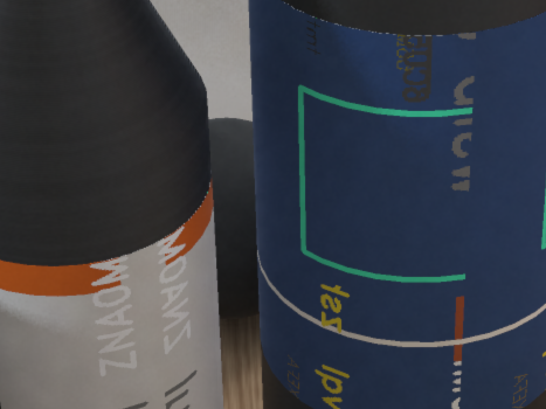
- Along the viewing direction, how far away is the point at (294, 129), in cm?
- 43.2 cm.
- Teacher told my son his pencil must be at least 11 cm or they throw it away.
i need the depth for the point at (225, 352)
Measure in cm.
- 55.5 cm.
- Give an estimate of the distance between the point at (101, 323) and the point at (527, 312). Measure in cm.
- 10.4 cm.
